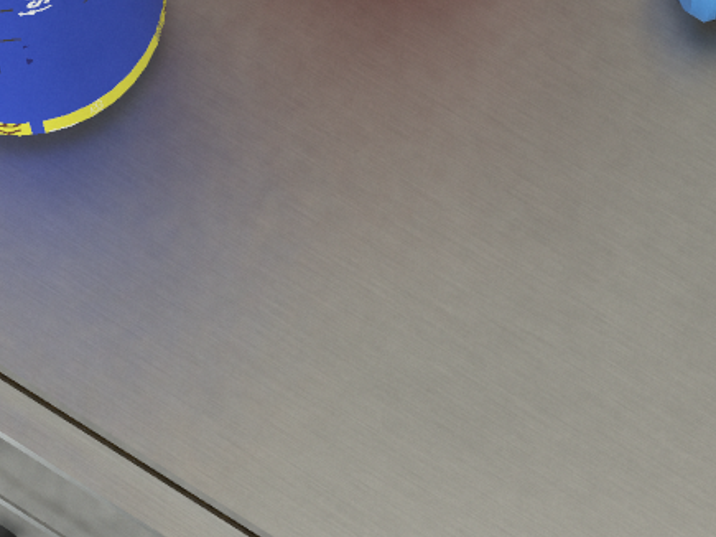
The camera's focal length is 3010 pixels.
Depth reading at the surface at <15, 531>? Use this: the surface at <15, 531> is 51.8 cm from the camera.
51.8 cm
